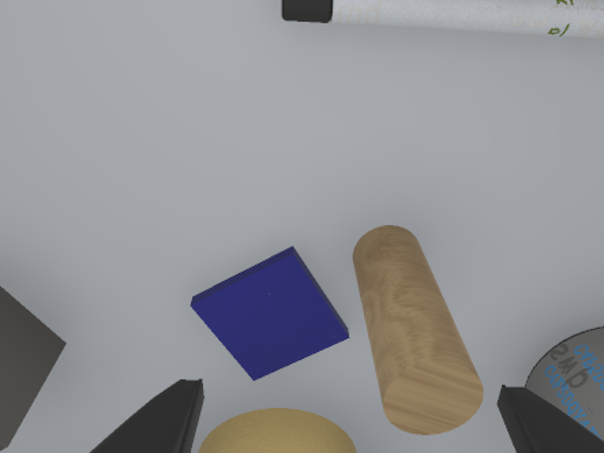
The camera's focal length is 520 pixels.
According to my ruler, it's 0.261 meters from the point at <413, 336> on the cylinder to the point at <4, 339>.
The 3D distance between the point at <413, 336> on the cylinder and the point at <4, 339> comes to 0.261 meters.
